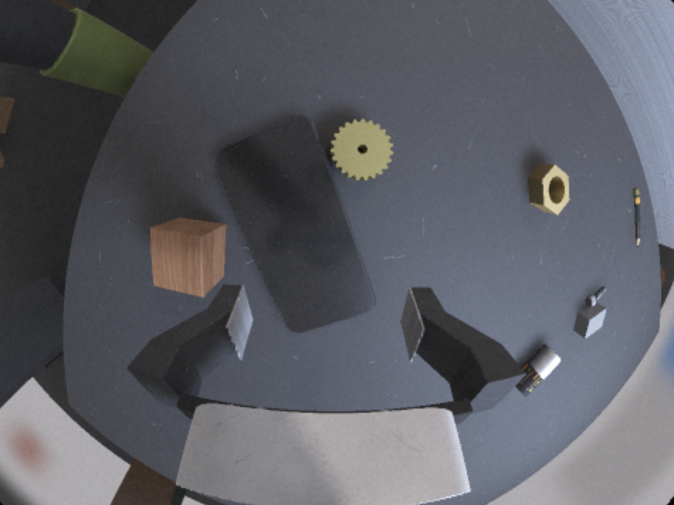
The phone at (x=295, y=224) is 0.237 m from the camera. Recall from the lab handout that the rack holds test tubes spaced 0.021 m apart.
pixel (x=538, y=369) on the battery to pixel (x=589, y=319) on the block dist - 0.125 m
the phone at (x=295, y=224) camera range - 0.237 m
